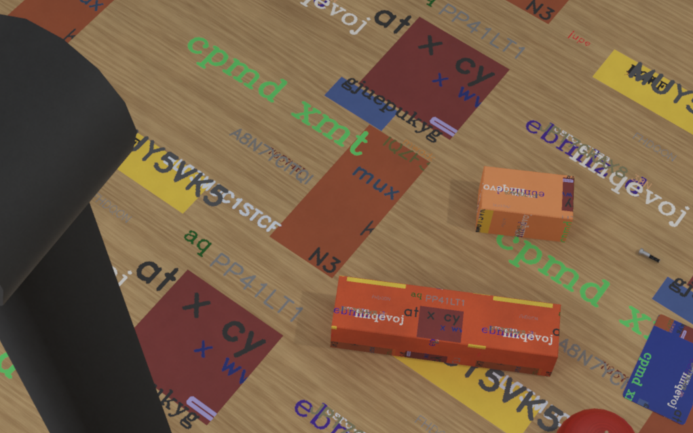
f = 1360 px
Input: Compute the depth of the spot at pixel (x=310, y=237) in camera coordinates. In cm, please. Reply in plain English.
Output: It's about 117.7 centimetres away.
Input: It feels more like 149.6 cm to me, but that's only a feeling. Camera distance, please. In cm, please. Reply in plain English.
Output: Looks like 117.7 centimetres.
